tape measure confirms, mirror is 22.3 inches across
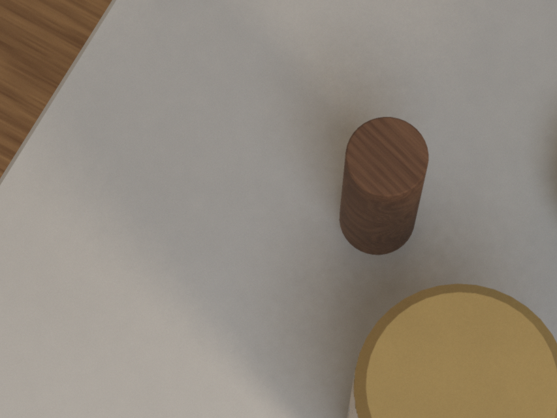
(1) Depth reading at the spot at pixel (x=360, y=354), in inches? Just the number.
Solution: 31.3
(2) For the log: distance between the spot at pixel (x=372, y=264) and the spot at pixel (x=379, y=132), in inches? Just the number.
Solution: 3.6
